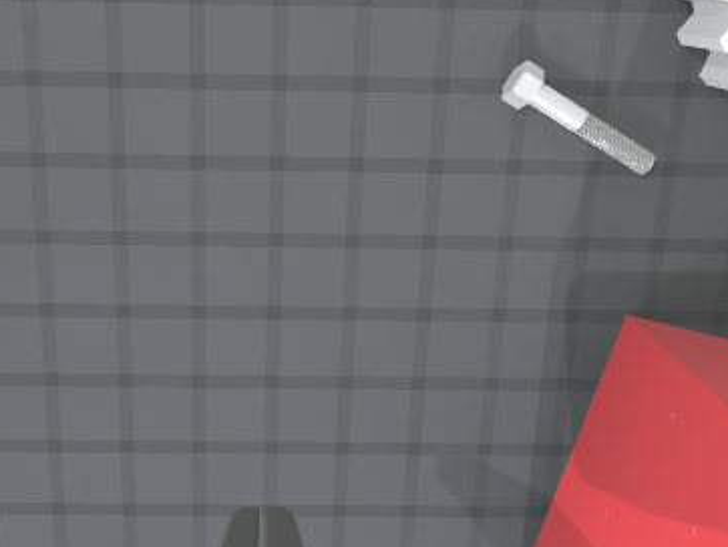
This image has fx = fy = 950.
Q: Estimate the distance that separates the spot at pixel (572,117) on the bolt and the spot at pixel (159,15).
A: 0.068m
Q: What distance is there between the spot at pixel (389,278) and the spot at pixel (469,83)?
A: 0.035m
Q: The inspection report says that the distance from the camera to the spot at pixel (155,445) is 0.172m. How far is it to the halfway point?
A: 0.086m
